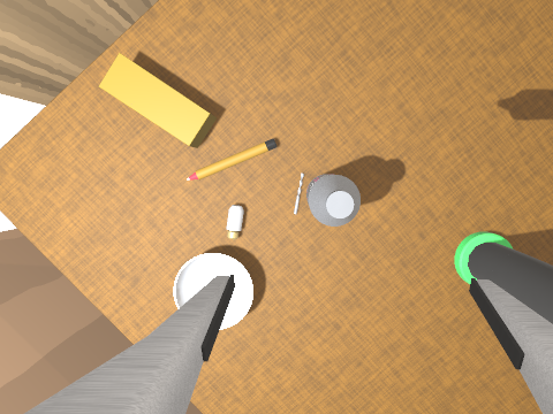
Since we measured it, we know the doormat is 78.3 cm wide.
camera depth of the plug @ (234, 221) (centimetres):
55.8
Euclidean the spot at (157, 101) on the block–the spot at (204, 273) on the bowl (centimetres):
26.4
